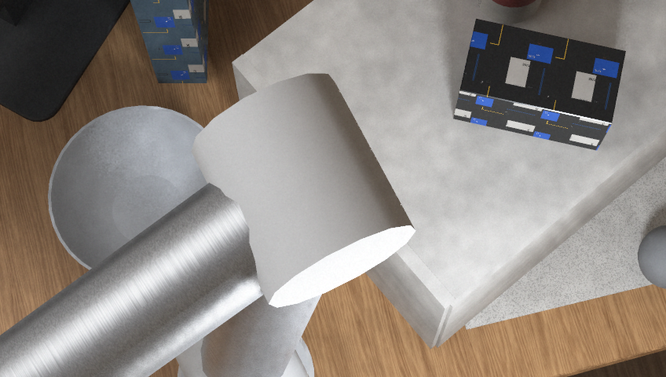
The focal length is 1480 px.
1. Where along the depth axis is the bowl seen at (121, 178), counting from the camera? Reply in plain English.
157.8cm, roughly.
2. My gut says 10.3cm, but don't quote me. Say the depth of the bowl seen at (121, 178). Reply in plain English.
About 157.8cm from the camera.
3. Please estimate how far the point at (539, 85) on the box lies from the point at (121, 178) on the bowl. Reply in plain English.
About 49.9cm.
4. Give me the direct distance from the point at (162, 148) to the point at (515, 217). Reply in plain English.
I'd say 42cm.
